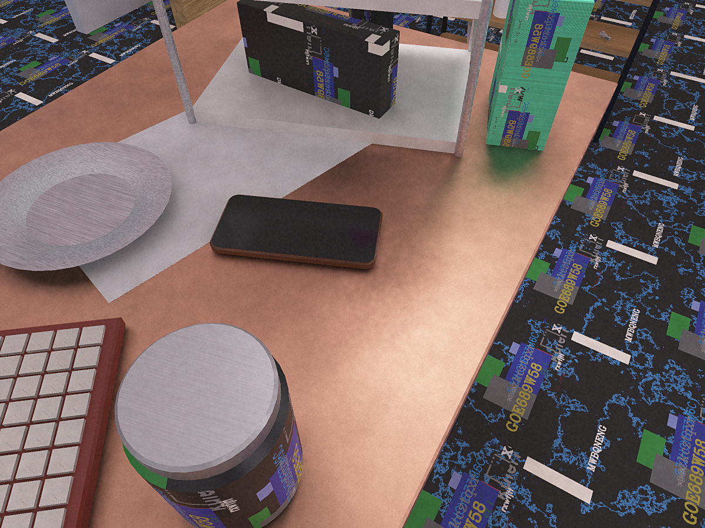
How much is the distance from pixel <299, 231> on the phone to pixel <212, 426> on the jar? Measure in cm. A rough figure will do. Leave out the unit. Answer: 25
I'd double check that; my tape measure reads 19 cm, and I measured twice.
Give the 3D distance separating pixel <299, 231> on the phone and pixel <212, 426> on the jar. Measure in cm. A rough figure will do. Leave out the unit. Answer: 19
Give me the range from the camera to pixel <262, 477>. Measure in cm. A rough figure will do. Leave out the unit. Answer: 19
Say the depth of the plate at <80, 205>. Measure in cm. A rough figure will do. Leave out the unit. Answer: 37
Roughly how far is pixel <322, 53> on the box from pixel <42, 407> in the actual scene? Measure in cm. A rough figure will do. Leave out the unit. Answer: 32
